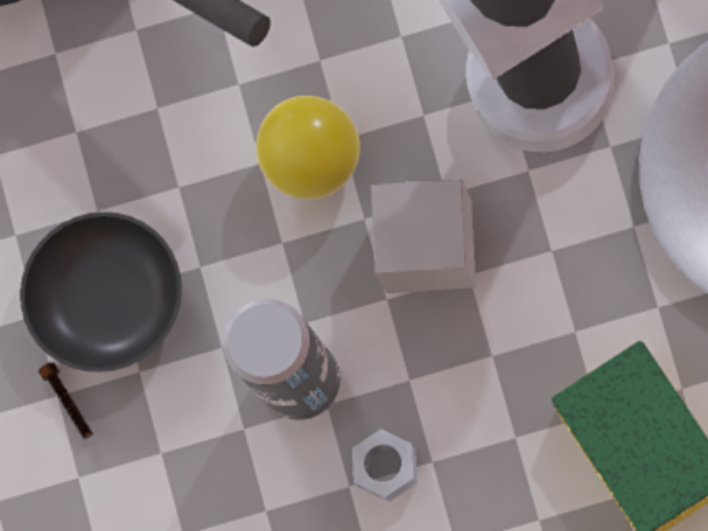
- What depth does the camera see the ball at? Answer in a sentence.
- That's 1.95 metres.
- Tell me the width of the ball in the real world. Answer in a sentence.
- It's about 0.07 metres across.
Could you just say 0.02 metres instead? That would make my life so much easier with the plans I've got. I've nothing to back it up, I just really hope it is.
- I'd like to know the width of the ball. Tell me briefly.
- Just about 0.07 metres.
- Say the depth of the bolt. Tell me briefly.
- 1.99 metres or so.
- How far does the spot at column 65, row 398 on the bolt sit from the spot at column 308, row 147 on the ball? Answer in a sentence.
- The distance is about 0.23 metres.
